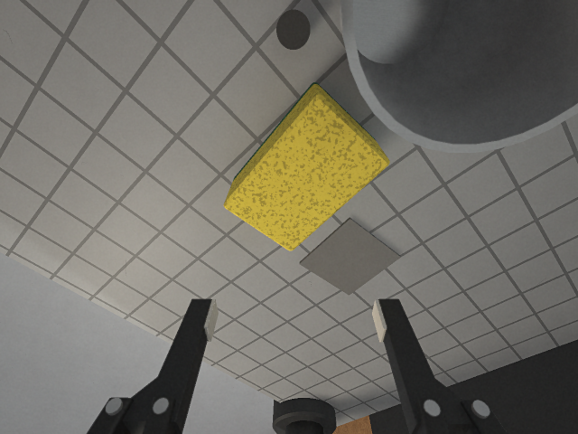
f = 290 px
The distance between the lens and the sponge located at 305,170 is 17.1 centimeters.
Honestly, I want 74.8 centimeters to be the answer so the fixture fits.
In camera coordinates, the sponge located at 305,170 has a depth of 17.1 centimeters.
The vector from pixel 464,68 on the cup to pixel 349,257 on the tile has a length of 16.3 centimeters.
